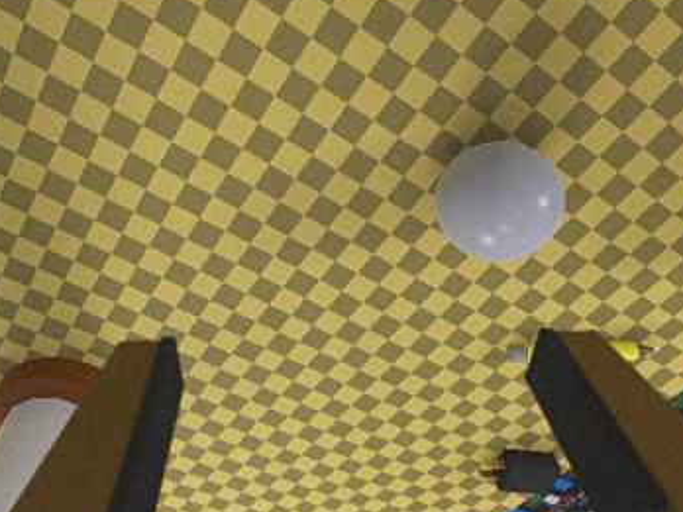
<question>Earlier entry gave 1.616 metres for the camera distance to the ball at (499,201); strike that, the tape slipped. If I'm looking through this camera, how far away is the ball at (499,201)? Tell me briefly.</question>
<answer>Estimated at 0.212 metres.</answer>
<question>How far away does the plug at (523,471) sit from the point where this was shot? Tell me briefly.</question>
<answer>Roughly 0.379 metres from the viewpoint.</answer>
